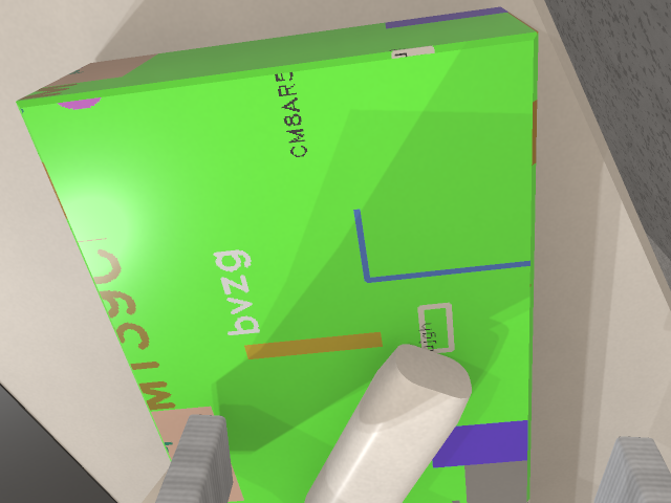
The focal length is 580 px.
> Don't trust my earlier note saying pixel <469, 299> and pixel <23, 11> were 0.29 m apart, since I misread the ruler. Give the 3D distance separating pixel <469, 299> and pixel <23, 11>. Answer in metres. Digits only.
0.089
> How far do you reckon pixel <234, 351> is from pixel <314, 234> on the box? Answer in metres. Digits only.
0.027
